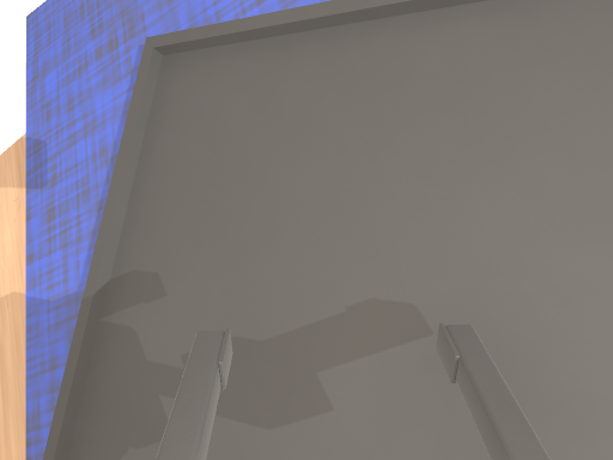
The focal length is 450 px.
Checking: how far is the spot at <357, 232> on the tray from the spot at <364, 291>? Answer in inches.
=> 0.9 in
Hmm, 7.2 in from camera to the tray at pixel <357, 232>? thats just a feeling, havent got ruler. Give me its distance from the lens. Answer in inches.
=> 7 in
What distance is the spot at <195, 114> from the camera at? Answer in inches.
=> 9.2 in
